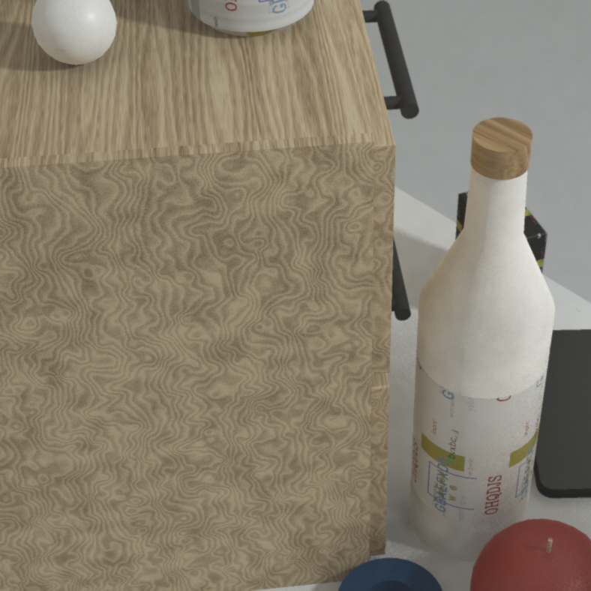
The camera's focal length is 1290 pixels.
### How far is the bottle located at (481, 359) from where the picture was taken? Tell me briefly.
The bottle located at (481, 359) has a depth from the camera of 70 centimetres.

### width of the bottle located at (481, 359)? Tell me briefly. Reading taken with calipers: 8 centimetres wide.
In reality, the bottle located at (481, 359) is 8 centimetres wide.

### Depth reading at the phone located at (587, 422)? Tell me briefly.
The range from the camera to the phone located at (587, 422) is 98 centimetres.

